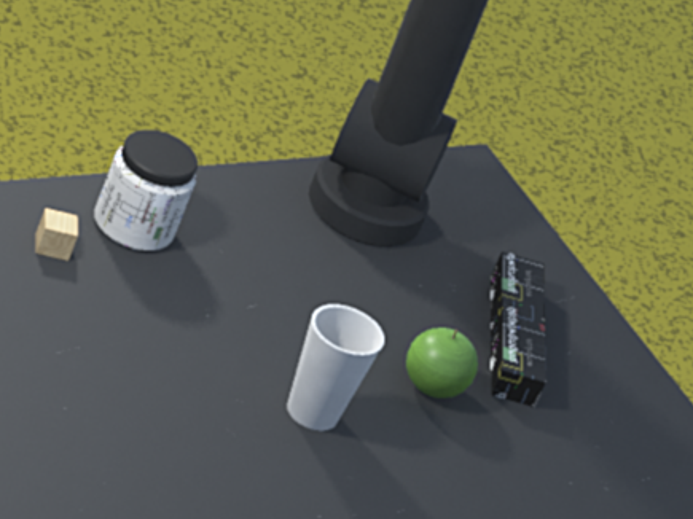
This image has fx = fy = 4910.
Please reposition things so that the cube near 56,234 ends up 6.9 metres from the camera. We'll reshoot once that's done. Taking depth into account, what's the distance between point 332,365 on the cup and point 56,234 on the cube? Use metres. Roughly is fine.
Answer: 0.3 metres
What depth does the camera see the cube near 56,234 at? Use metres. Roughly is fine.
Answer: 4.9 metres
